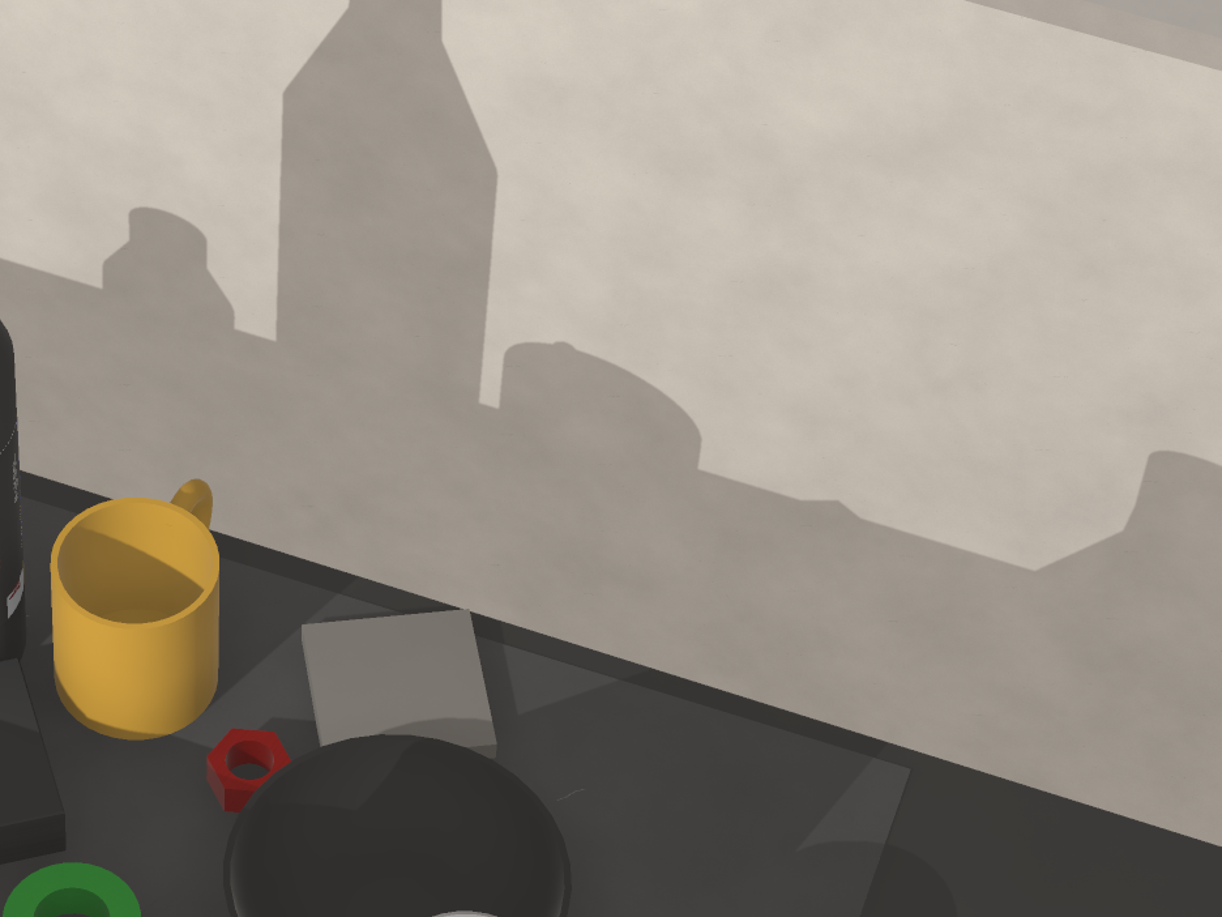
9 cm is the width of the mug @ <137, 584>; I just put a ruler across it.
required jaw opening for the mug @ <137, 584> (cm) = 9
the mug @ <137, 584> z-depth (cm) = 239
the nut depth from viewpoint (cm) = 234
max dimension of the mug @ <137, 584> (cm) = 13
